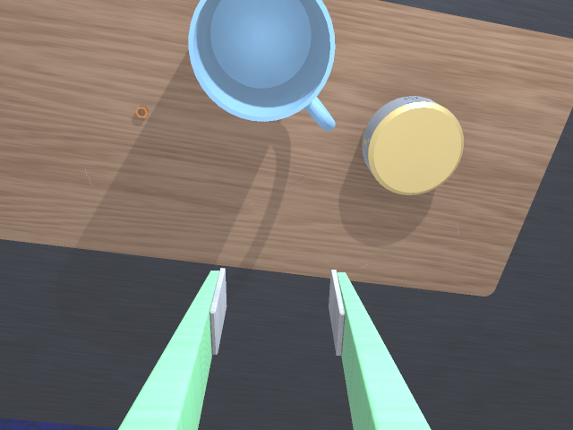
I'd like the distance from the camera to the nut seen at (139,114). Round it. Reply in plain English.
Maybe 41cm.
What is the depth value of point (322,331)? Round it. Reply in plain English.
About 52cm.
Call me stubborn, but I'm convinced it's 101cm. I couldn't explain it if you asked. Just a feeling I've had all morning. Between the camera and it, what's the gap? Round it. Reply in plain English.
That's 52cm.
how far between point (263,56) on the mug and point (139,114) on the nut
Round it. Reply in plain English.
They're about 12cm apart.
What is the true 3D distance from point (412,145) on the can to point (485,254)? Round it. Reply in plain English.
17cm
